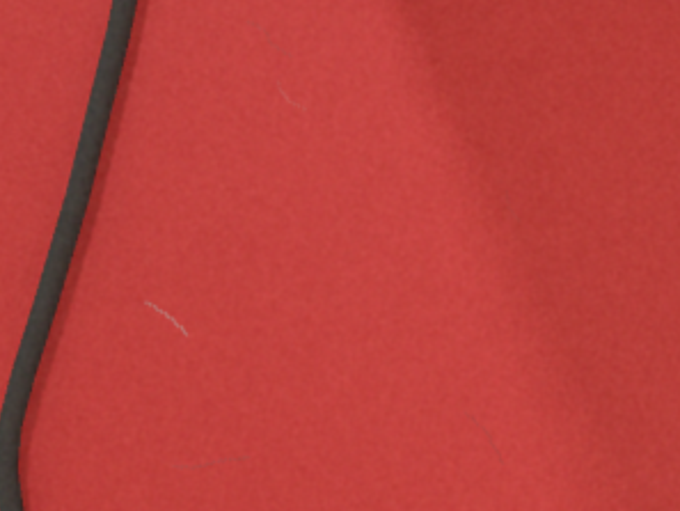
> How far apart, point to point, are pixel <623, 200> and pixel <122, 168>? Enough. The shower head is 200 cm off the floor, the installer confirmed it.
10.8 cm
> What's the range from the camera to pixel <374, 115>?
24 cm
